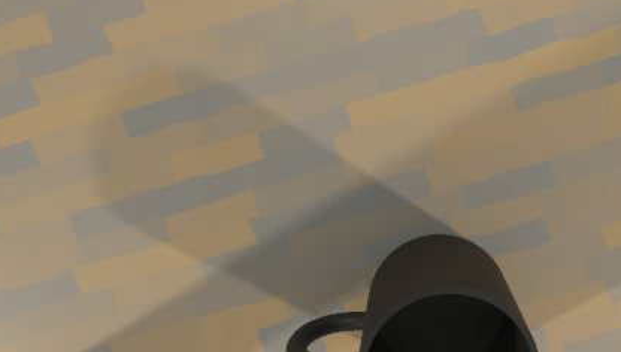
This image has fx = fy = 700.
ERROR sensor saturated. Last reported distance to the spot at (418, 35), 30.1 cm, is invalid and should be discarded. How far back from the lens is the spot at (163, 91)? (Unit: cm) 39.6 cm
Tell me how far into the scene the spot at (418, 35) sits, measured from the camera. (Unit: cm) 37.3 cm
